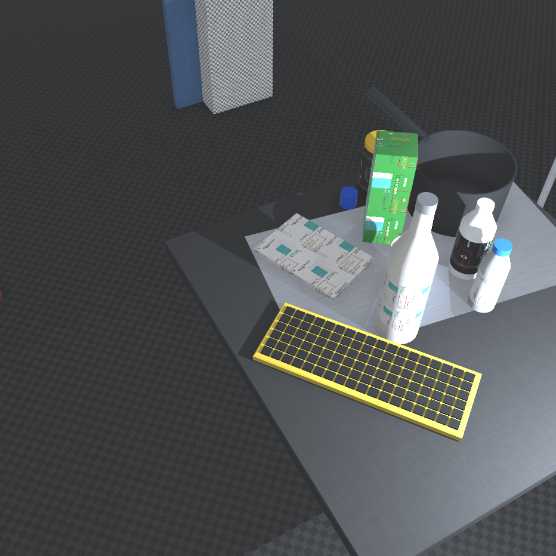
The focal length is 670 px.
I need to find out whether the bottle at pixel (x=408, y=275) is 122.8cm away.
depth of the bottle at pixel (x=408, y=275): 102.1cm
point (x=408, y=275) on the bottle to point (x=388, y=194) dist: 24.6cm
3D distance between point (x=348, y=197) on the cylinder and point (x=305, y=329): 33.6cm
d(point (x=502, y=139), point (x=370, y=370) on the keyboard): 216.5cm
